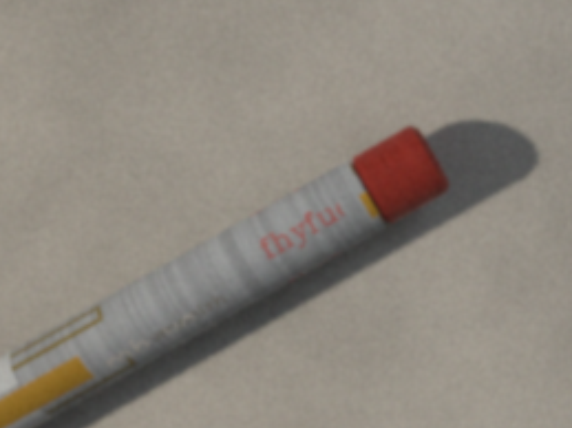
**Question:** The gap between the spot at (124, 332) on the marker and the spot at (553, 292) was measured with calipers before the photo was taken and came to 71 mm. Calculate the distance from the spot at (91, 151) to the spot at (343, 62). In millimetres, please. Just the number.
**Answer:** 44

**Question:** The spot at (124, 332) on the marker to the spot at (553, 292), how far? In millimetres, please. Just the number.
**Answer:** 71

